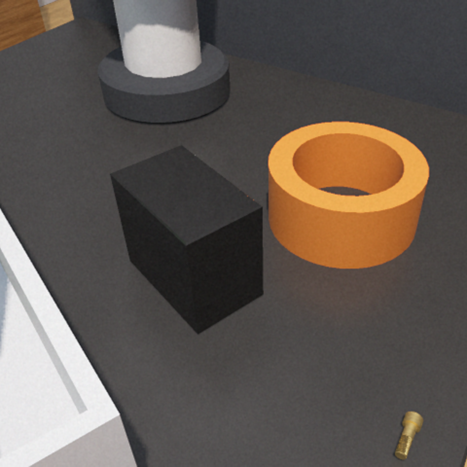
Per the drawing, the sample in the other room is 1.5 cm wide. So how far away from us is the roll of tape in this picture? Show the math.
Physical span ≈ 10.1 cm
Endpoints: (269, 195), (423, 195)
Apparent span = 423 - 269 = 154 px
Focal length ≈ 550 px
Distance = focal length × physical span / apparent span = 550 × 10.1 / 154 = 36.1 cm
